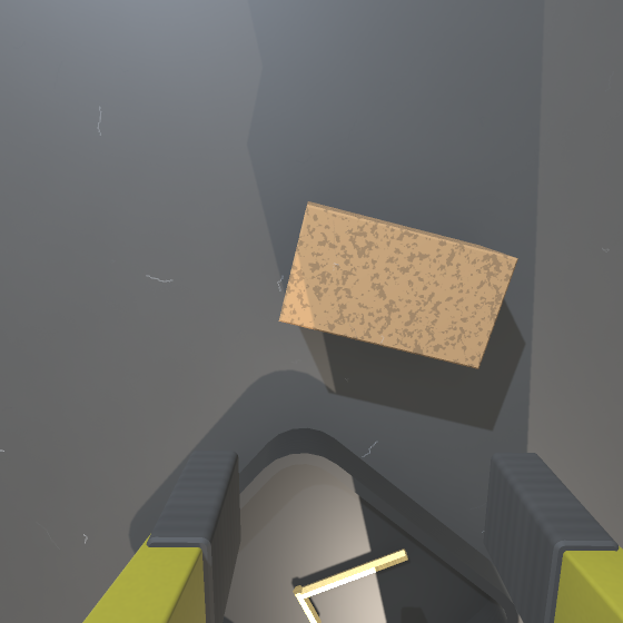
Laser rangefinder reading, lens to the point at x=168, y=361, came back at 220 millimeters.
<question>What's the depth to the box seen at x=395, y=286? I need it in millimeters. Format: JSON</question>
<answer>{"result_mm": 168}</answer>
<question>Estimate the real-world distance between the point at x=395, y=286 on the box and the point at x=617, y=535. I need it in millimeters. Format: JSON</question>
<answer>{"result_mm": 191}</answer>
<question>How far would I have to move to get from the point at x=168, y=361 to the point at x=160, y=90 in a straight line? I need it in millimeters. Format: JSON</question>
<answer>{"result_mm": 114}</answer>
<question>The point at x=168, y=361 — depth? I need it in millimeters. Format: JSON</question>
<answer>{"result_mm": 220}</answer>
